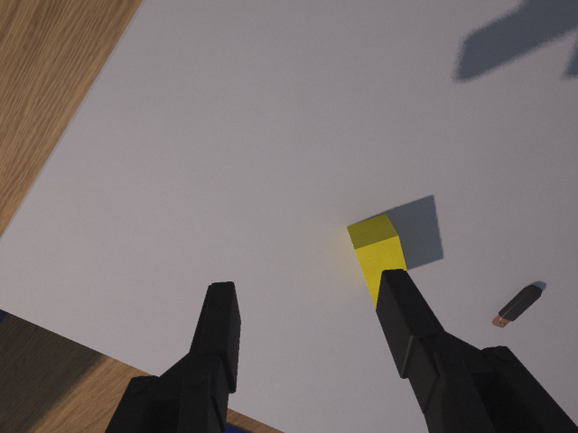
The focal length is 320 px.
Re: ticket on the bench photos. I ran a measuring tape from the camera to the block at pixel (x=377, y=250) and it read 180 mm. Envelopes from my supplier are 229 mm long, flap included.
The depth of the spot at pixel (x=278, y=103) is 160 mm.
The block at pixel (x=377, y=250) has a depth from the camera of 180 mm.
